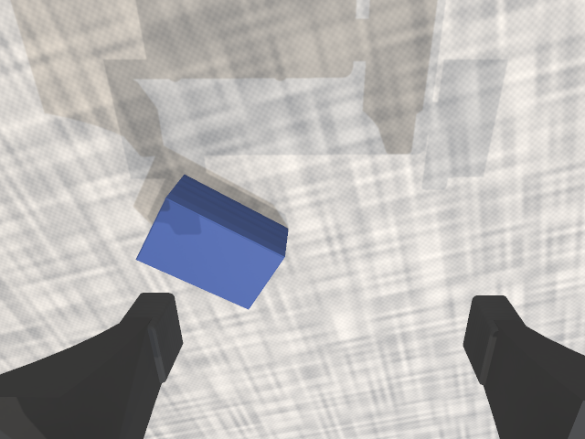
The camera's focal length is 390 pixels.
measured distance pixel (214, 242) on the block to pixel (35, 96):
0.086 m
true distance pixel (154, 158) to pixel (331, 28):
0.086 m
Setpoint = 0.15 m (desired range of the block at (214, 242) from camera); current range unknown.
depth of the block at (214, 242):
0.155 m
